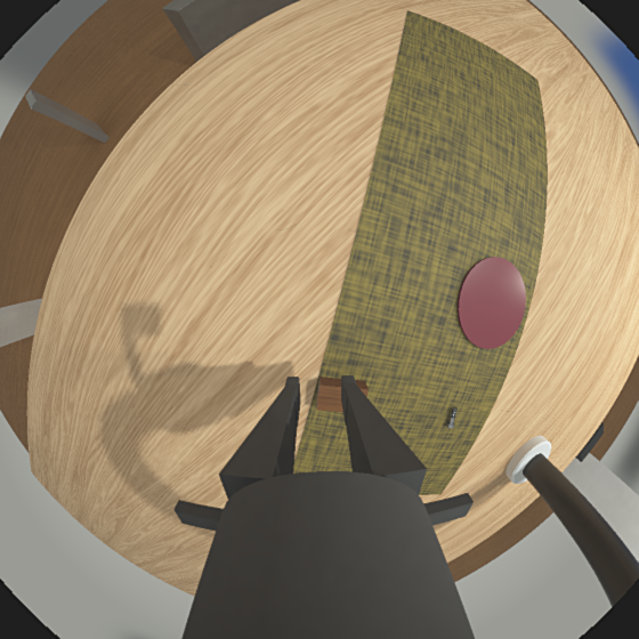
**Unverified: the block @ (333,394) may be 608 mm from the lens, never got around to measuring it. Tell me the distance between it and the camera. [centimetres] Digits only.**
22.5

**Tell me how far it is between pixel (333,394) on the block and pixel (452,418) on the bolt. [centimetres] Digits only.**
14.6

